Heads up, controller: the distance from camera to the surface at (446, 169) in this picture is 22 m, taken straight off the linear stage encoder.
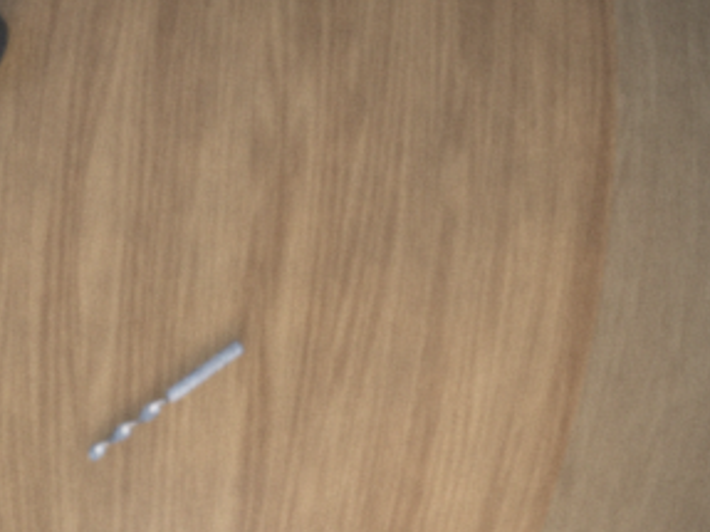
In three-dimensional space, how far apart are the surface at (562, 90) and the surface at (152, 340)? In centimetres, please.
approximately 21.6 centimetres
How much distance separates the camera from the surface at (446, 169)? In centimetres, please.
That 22 m doesn't fit this picture. I'd estimate 22.2 centimetres.
